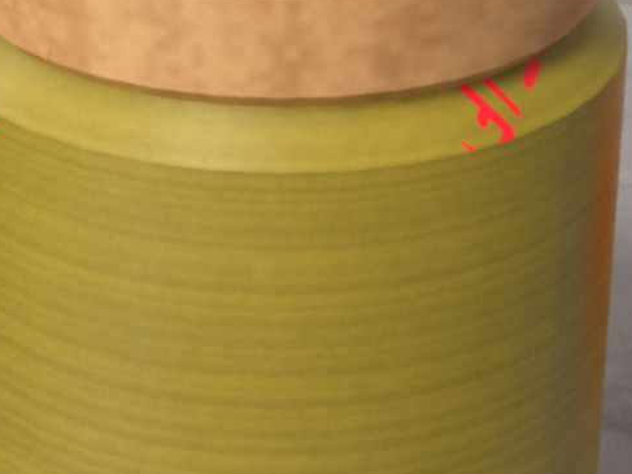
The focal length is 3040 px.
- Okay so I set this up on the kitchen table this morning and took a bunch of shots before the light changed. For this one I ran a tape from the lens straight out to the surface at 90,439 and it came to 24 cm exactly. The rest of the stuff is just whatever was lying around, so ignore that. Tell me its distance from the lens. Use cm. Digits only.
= 24
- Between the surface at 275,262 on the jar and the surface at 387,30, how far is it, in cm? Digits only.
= 2
